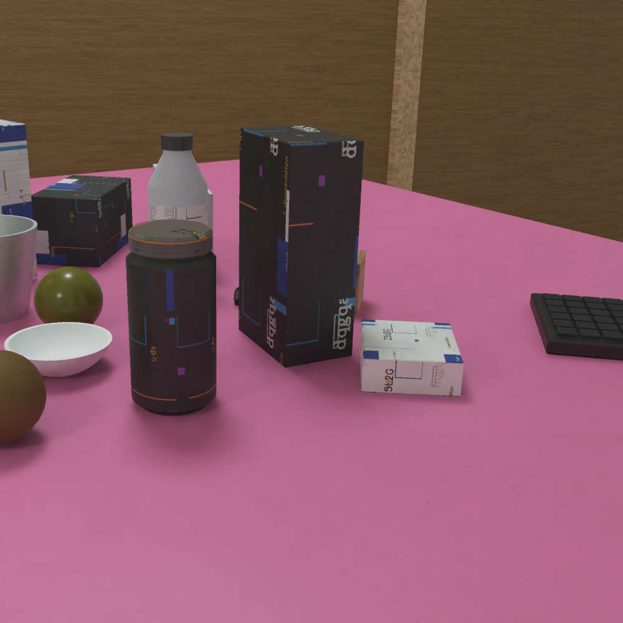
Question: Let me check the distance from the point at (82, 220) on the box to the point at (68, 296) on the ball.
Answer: approx. 21.9 cm

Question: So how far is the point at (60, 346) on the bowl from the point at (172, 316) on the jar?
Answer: approx. 16.6 cm

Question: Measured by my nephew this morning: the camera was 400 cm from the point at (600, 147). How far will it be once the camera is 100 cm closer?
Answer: 300 cm

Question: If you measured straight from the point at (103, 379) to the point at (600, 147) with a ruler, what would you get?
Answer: approx. 383.1 cm

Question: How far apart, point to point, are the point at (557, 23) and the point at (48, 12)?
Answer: approx. 219.9 cm

